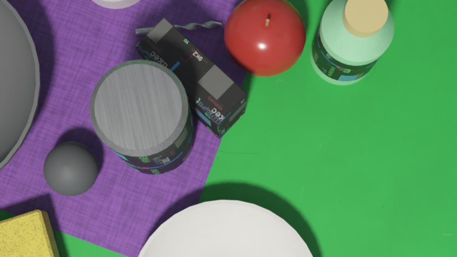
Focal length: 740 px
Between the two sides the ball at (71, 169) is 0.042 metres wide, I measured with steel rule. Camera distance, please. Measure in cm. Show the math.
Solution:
Actual size ≈ 4.2 cm, as given
Endpoints: (43, 168), (98, 168)
Size in pixels = 98 − 43 = 55 px
Depth = focal length × actual size / size in pixels = 740 × 4.2 / 55 = 56.5 cm
